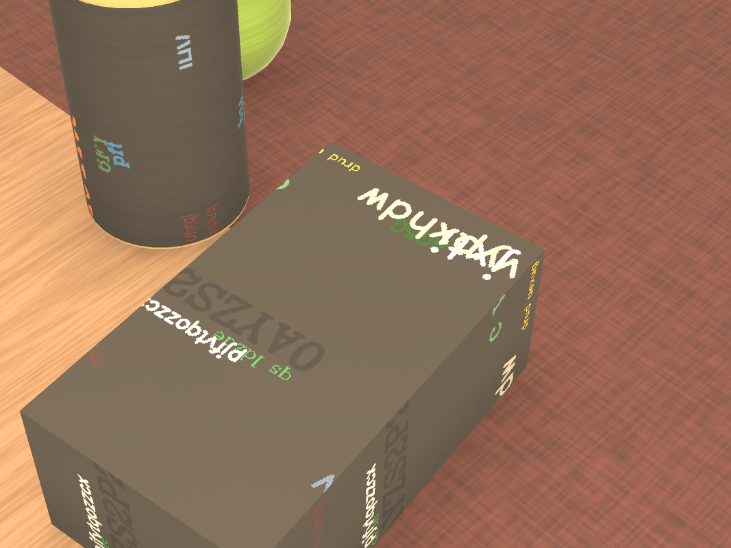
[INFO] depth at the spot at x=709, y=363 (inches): 19
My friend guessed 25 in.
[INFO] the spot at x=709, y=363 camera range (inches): 19
